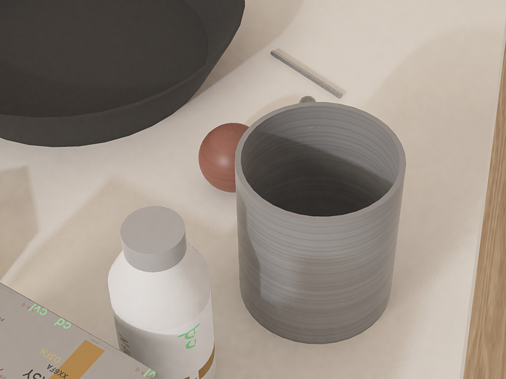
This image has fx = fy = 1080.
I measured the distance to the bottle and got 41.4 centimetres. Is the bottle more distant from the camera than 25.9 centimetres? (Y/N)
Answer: Y
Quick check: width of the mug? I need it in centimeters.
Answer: 6.9 centimetres wide.
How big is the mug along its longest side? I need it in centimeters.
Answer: It's 10.8 centimetres long.
